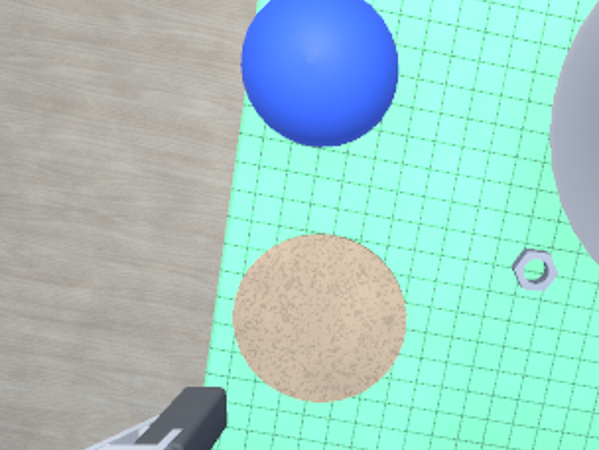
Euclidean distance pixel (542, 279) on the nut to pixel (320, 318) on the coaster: 4.5 in
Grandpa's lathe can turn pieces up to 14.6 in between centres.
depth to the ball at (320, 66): 10.2 in
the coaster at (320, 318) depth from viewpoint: 13.2 in
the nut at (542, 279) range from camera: 12.4 in
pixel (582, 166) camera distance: 11.7 in
